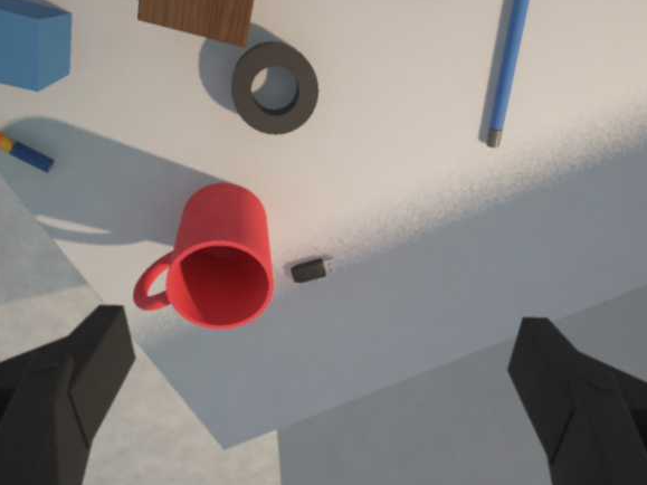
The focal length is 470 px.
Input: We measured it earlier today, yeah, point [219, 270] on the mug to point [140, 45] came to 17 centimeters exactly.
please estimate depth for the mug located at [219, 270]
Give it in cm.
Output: 37.6
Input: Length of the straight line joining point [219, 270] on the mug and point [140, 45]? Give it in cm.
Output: 17
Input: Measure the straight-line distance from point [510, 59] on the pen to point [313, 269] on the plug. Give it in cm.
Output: 22.2
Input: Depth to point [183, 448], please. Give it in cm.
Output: 168.7
